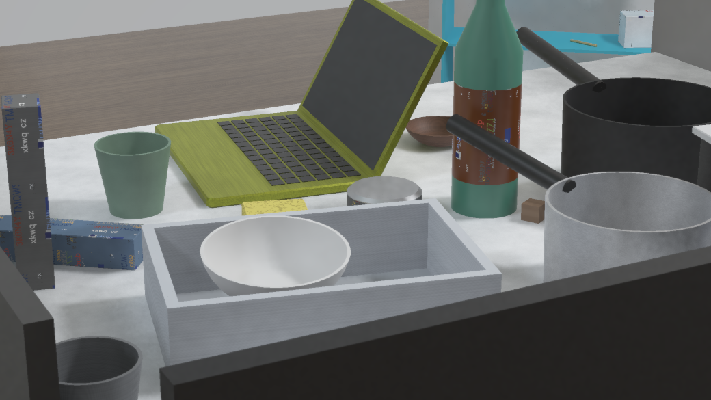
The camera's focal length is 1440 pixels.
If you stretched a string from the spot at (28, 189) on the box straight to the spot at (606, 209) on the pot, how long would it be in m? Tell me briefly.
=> Looks like 0.59 metres.
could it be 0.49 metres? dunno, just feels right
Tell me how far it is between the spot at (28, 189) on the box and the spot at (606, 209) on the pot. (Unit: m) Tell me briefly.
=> approx 0.59 metres
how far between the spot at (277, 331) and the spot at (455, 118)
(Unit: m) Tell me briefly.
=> About 0.41 metres, straight-line.
